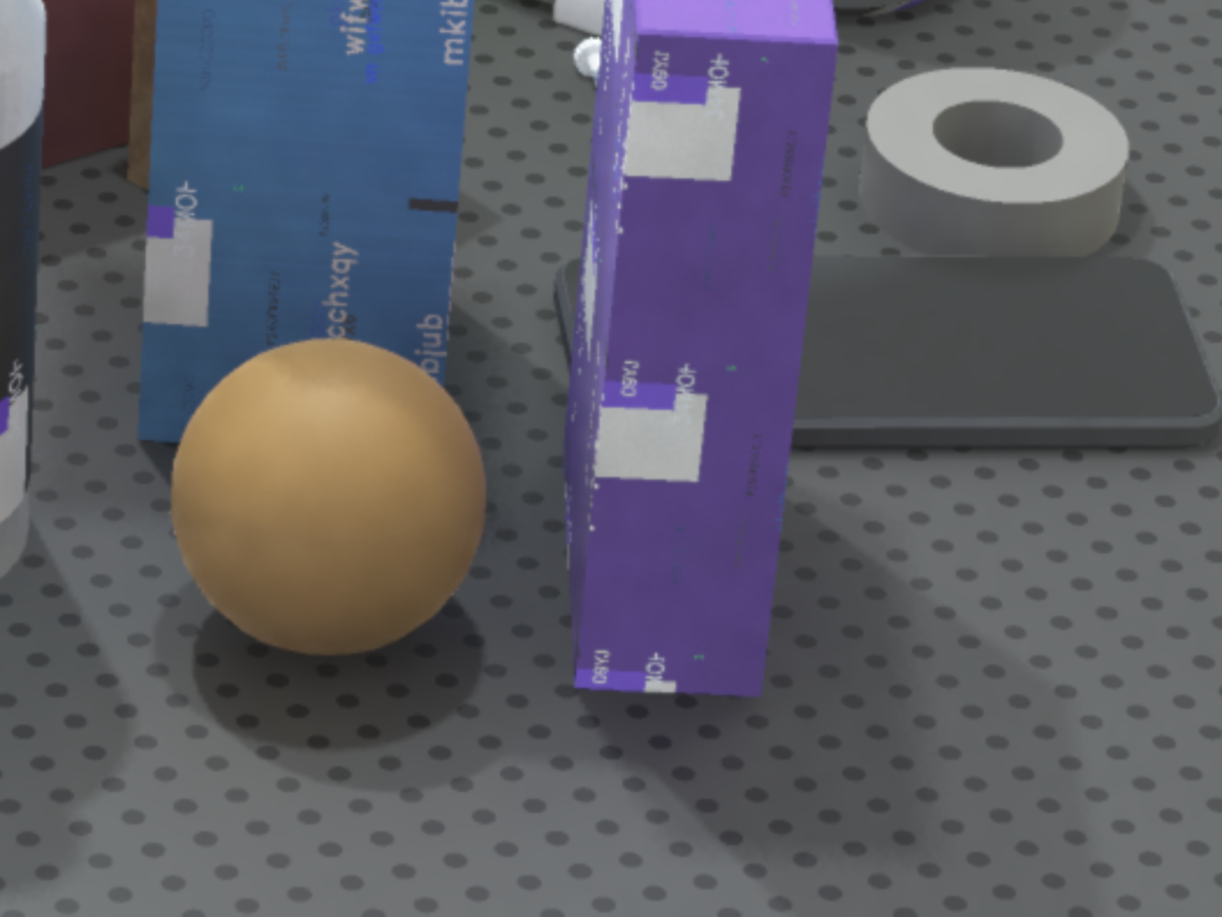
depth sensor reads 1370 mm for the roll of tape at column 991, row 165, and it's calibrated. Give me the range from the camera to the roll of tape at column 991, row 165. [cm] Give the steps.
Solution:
Distance from the camera ≈ 137.0 cm, as given
Answer: 137.0 cm
